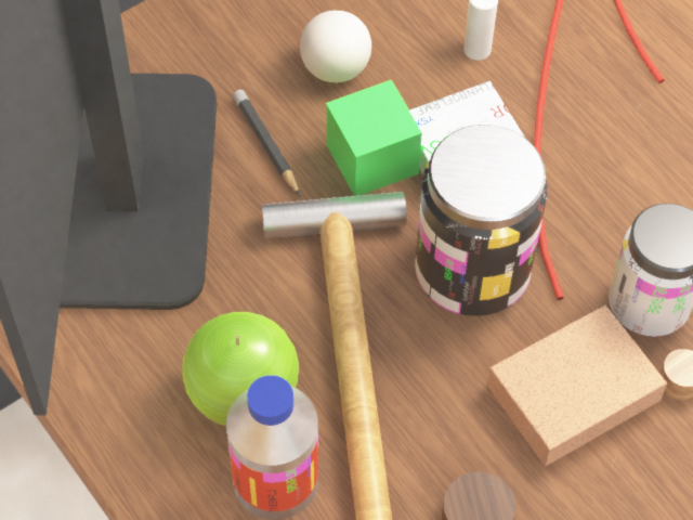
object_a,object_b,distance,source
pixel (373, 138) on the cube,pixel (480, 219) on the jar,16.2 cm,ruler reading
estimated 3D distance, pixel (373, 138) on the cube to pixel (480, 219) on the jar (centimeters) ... 16.2
